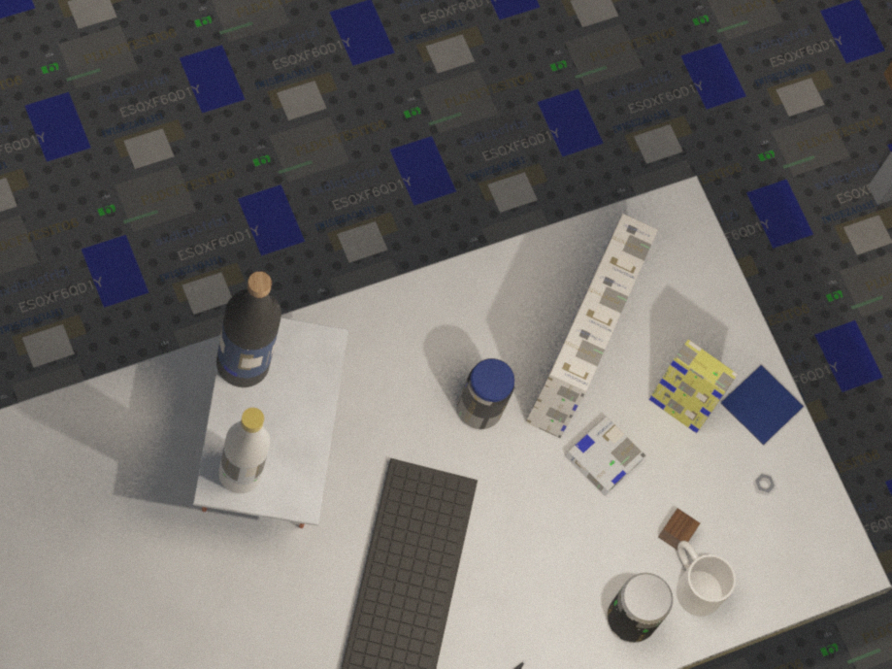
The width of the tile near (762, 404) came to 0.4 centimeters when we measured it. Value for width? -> It looks closer to 9 centimeters, so I'd double-check that 0.4 centimeters.
